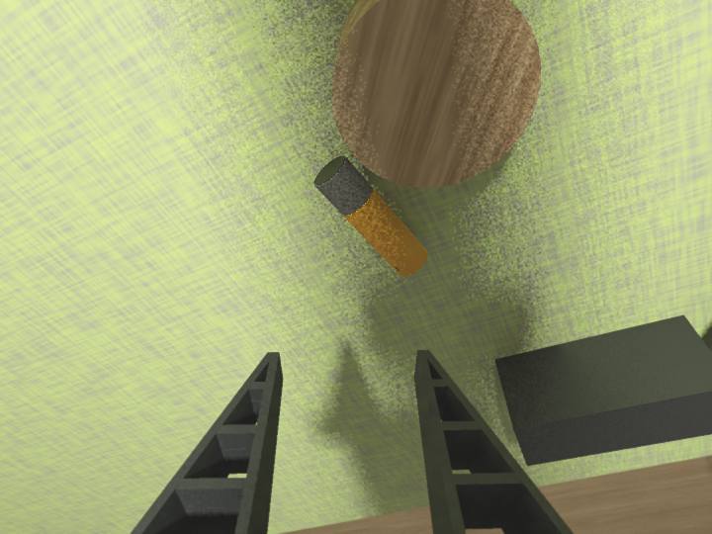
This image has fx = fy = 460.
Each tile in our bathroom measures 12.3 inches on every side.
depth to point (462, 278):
7.7 inches.
